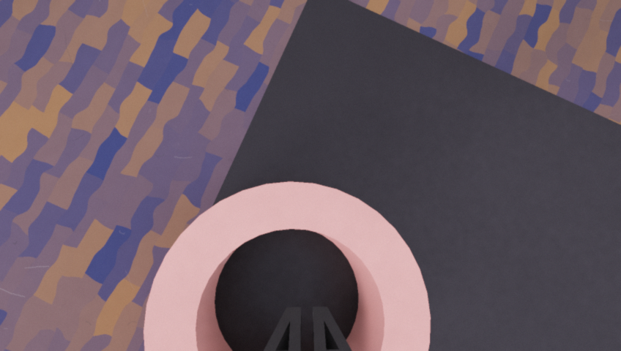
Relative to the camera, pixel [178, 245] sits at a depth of 151 millimetres.
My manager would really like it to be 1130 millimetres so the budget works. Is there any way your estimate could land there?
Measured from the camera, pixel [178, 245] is 151 millimetres away.
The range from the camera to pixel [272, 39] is 215 millimetres.
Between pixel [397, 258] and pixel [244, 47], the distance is 141 millimetres.
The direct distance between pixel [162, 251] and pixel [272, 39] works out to 131 millimetres.
